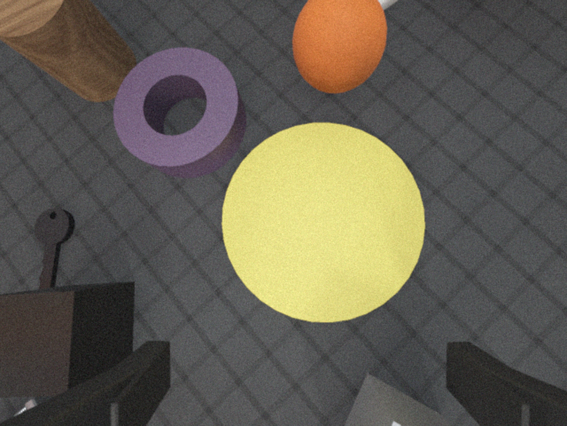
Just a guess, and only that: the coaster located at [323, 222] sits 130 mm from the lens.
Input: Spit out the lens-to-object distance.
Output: roughly 127 mm
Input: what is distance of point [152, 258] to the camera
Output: roughly 134 mm
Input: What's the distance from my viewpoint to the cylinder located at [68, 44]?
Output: roughly 117 mm
